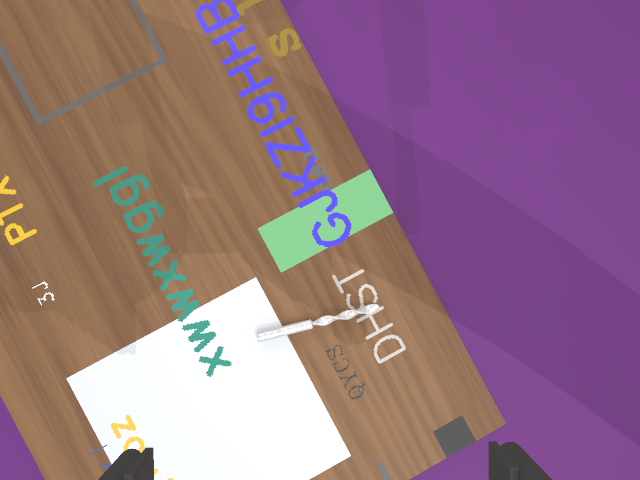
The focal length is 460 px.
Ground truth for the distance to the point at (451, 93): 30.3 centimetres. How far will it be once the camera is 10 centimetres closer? 20.3 centimetres
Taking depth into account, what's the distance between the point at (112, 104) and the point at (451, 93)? approx. 21.7 centimetres
